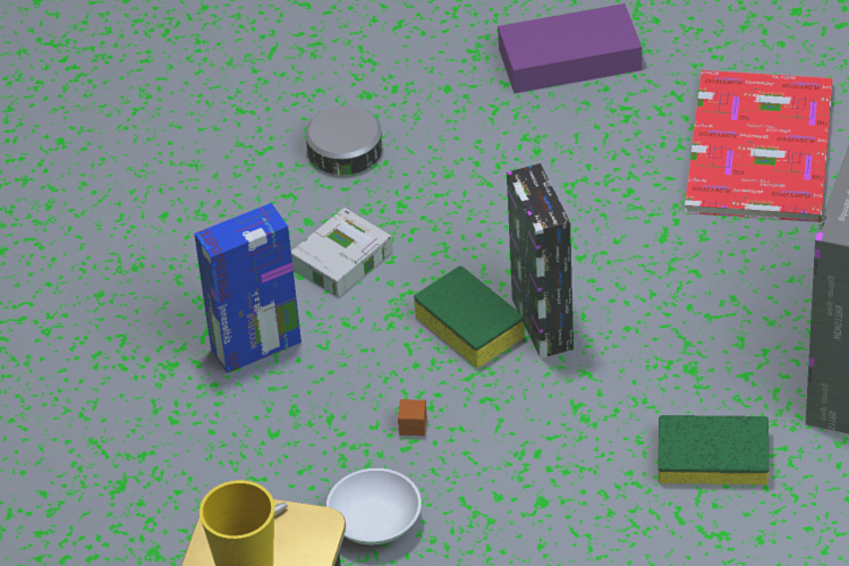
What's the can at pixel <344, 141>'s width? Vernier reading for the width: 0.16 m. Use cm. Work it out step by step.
Physical size = 16.0 cm (your figure)
No estimate is needed, so the answer is 16.0 cm.
